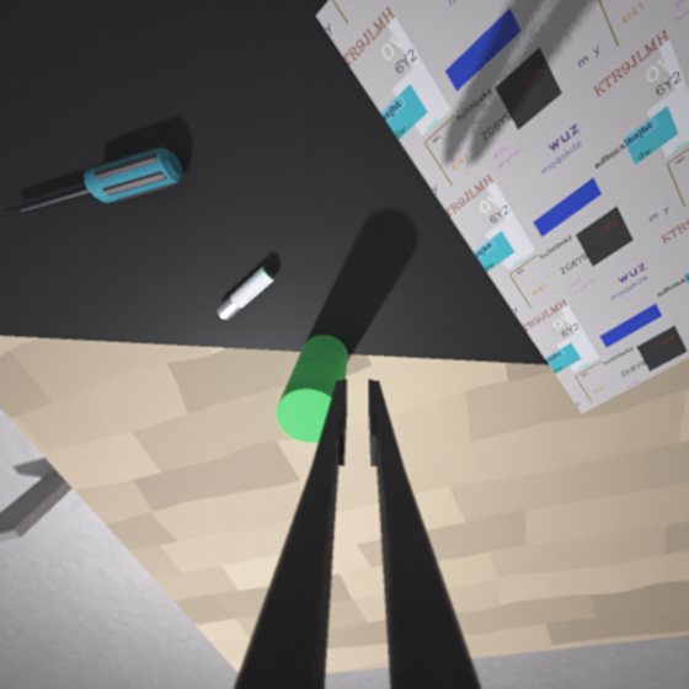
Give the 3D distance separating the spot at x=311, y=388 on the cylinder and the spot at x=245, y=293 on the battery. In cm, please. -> 8.5
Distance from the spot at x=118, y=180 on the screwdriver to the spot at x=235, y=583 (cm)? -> 38.9
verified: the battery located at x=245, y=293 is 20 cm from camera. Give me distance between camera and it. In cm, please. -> 20
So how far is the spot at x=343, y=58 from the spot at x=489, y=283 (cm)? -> 15
